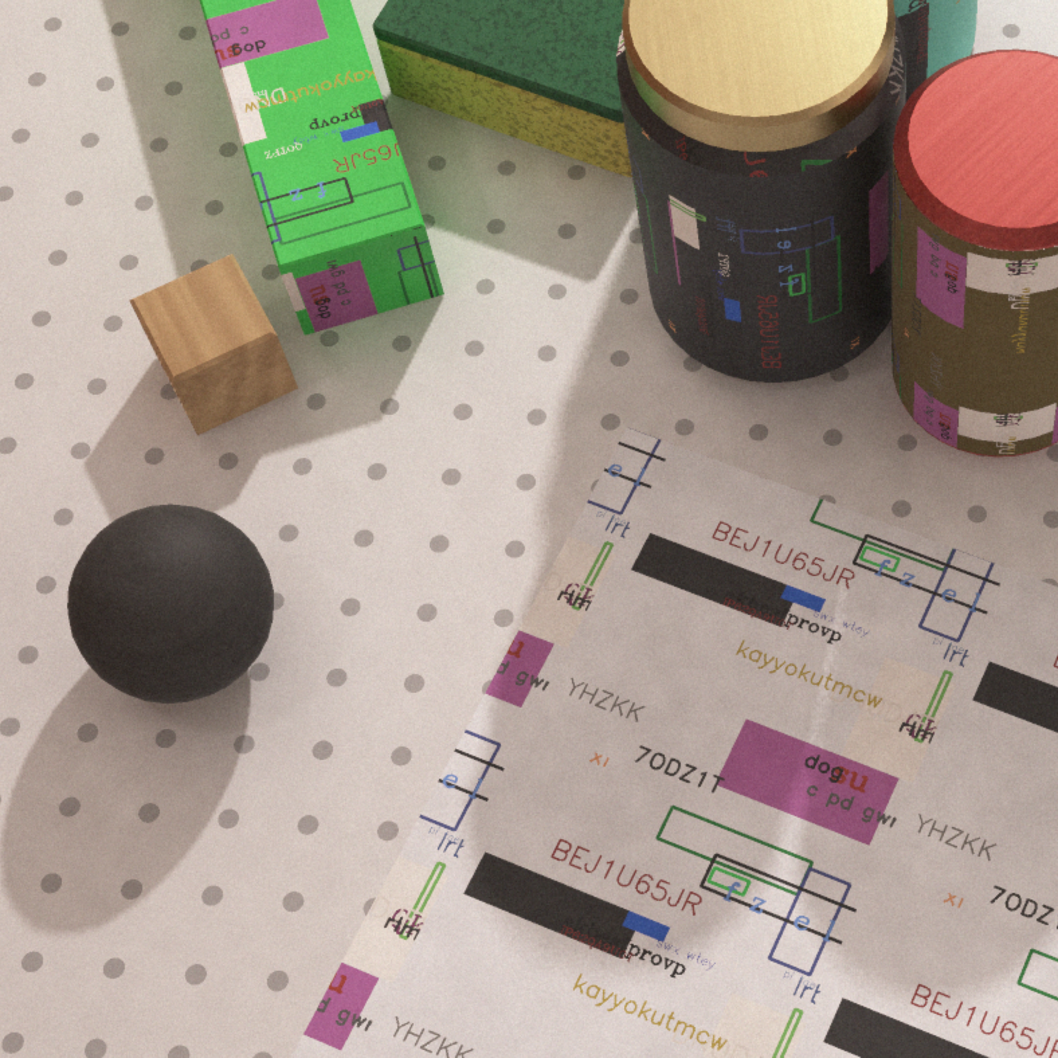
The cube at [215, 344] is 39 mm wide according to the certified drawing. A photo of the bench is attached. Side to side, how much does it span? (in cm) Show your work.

True size ≈ 3.9 cm (as stated)
Answer: 3.9 cm
